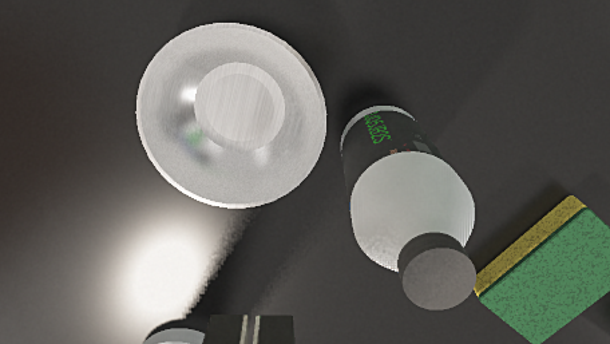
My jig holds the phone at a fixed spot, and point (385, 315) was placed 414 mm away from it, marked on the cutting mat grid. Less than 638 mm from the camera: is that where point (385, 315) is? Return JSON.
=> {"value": true}
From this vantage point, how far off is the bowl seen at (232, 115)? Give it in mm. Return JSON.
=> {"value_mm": 346}
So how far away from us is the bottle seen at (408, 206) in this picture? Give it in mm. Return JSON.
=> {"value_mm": 216}
